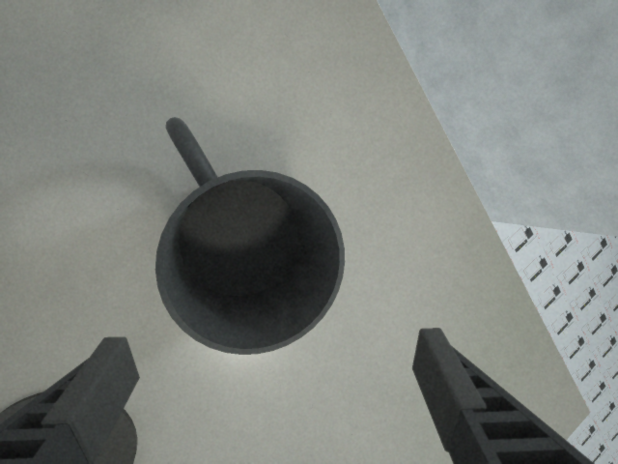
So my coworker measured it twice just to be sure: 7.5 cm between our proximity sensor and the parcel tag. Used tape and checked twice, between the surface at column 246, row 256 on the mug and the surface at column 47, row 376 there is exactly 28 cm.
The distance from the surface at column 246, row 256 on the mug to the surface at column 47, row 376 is 28 cm.
